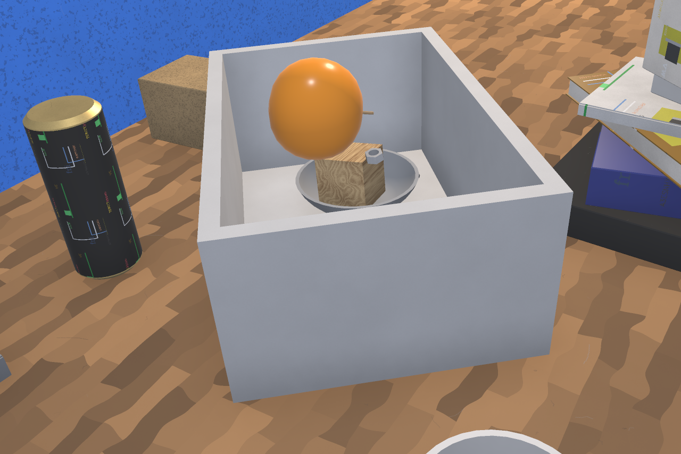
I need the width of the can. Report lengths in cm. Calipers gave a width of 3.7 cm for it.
3.7 cm

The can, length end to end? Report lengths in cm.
10 cm

